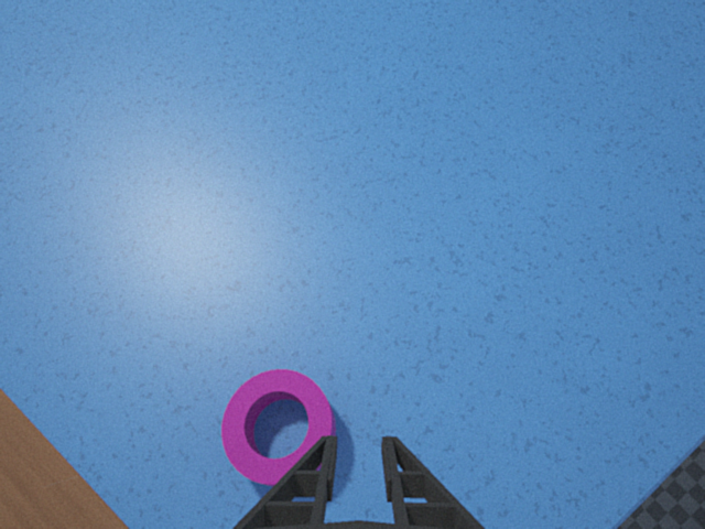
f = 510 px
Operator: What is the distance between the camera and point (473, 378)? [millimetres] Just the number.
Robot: 269
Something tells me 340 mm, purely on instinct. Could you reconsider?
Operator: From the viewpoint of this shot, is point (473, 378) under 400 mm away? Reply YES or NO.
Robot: YES
